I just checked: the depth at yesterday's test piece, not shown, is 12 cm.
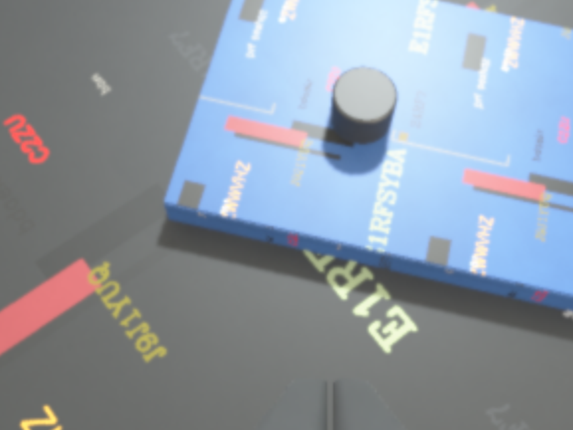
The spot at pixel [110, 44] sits 45.5 cm from the camera.
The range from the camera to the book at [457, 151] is 40.8 cm.
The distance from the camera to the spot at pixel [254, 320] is 39.4 cm.
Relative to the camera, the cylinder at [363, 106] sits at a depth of 39.1 cm.
